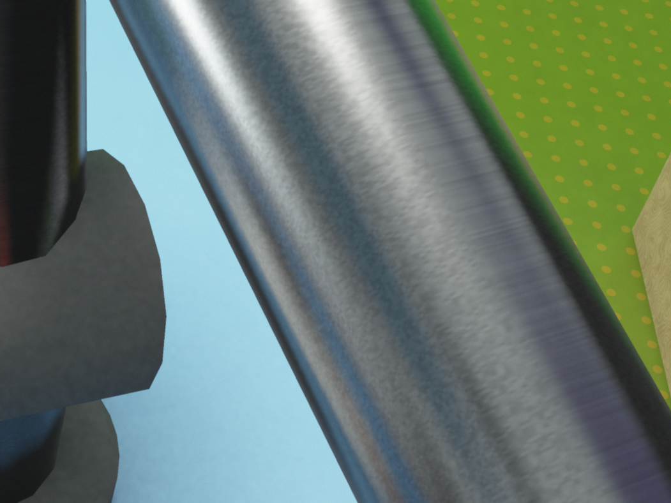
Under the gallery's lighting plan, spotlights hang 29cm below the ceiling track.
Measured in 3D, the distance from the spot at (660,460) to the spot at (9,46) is 31cm.
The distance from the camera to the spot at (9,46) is 61cm.
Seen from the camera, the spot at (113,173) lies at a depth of 68cm.
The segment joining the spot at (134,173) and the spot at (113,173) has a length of 27cm.
